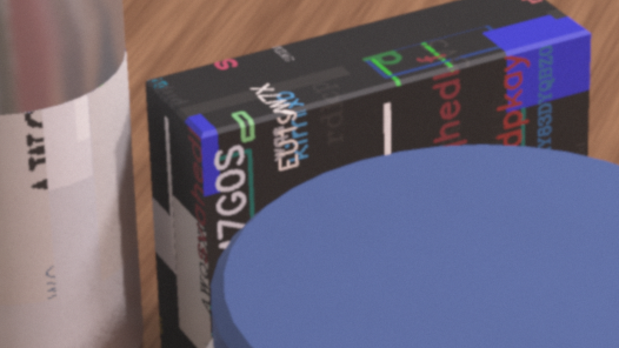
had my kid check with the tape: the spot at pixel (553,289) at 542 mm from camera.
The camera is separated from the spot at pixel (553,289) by 542 mm.
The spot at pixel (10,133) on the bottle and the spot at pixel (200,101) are 53 mm apart.
